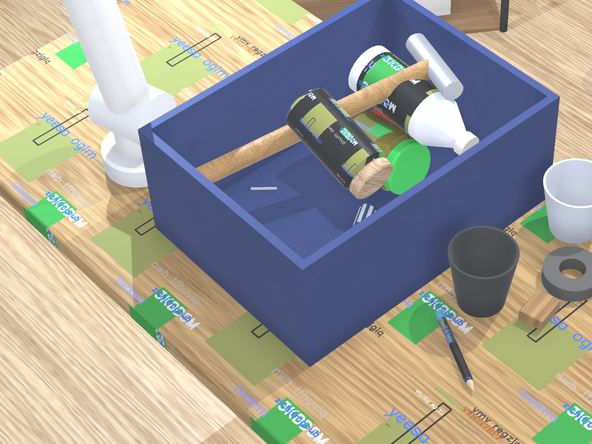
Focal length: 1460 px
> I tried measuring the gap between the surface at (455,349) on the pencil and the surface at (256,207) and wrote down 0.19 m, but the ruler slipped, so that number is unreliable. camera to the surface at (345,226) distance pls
About 1.83 m
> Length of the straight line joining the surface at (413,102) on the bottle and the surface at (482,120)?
About 0.14 m
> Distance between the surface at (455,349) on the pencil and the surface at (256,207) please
About 0.34 m
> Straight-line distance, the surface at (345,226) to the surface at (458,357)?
About 0.25 m
